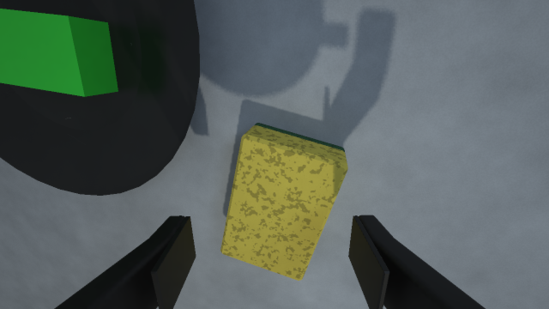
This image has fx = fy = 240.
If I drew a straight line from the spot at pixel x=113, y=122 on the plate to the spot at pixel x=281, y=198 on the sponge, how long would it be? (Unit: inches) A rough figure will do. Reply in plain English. 6 inches or so.
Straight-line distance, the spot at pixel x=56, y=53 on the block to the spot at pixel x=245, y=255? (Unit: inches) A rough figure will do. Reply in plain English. roughly 7 inches
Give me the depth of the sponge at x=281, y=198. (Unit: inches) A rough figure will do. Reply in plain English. Depth: 6 inches.
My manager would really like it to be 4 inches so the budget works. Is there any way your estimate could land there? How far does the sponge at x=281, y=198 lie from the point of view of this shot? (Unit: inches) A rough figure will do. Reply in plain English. Maybe 6 inches.
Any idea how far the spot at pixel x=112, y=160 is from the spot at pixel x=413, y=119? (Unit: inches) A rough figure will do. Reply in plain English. Close to 9 inches.
